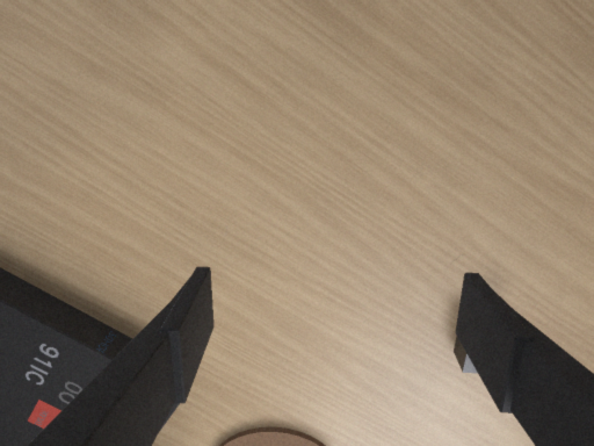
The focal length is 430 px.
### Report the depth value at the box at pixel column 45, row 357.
24.3 centimeters

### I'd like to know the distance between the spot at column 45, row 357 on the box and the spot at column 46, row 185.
9.8 centimeters

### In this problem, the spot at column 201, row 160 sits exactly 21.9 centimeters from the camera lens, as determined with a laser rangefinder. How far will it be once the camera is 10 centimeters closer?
11.9 centimeters

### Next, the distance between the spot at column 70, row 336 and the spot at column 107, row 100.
13 centimeters

